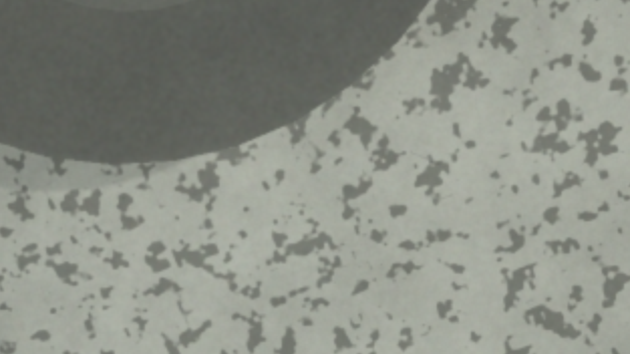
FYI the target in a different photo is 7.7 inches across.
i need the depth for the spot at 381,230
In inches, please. 8.8 inches
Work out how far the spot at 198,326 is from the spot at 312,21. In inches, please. 4.6 inches
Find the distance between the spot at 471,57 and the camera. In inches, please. 8.5 inches
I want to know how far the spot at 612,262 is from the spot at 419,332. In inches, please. 2.9 inches
